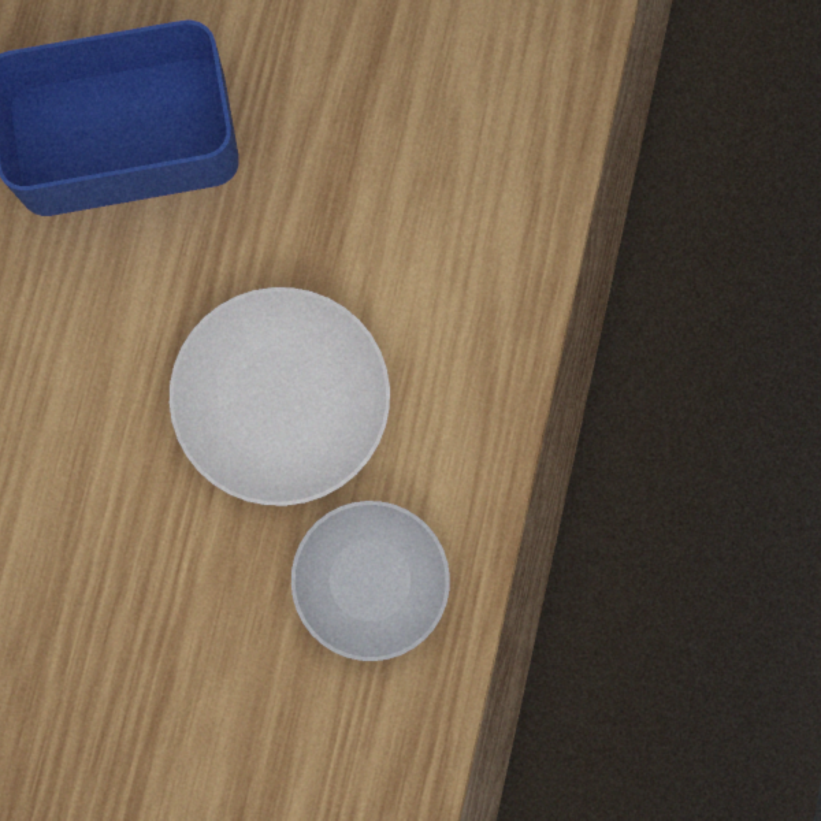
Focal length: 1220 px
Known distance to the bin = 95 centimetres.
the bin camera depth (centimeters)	95
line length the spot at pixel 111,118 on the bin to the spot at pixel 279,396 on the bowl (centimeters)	26
